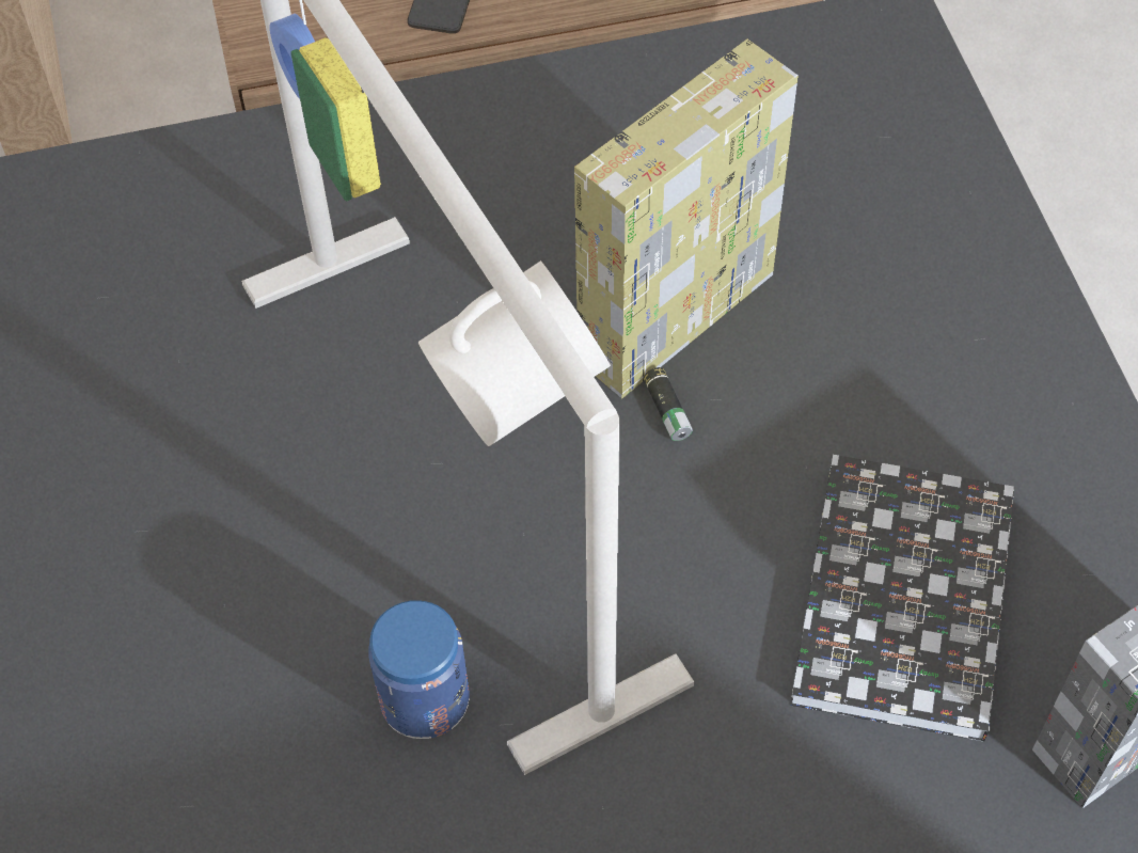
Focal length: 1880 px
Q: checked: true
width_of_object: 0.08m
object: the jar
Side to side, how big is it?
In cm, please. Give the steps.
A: True size = 8.0 cm (from the question)
There's nothing to calculate: the width is 8.0 cm.
